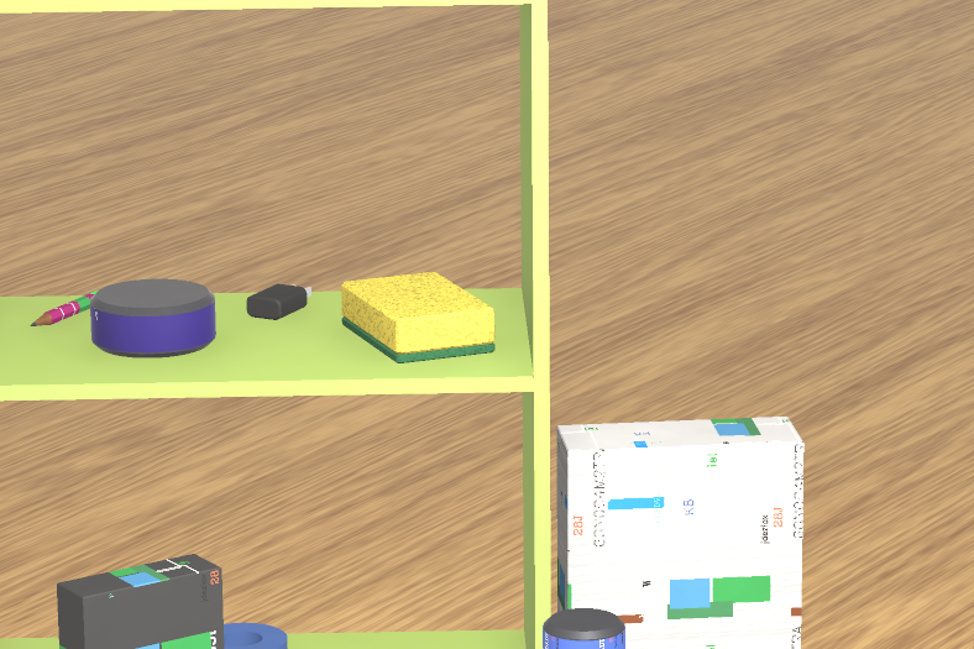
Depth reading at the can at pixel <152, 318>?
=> 8.7 feet.
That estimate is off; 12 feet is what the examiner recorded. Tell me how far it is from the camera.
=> 12 feet.
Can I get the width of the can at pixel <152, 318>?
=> 0.4 feet.
